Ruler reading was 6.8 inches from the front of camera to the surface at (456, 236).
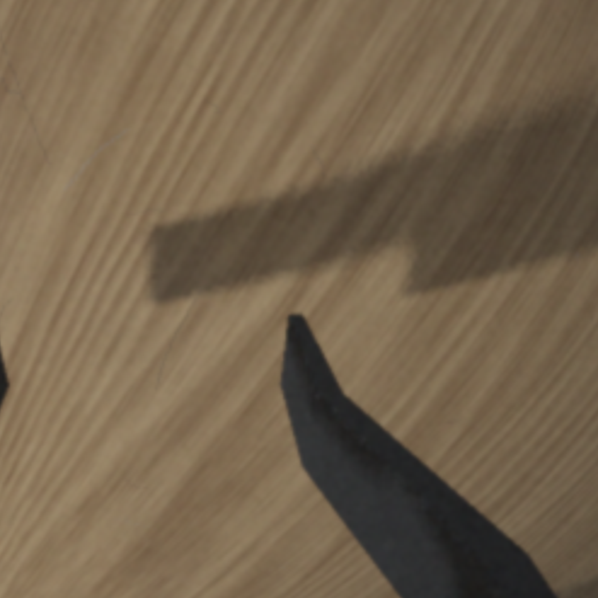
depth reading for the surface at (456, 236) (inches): 6.8
